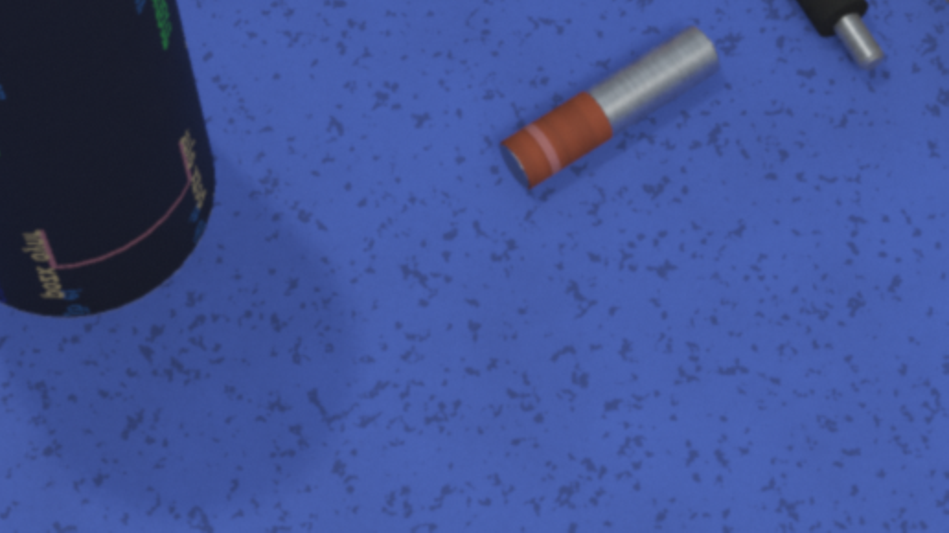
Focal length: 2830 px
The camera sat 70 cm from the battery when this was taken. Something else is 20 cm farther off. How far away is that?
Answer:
Going by the figure you gave, it's 90 cm.
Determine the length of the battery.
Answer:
6 cm.
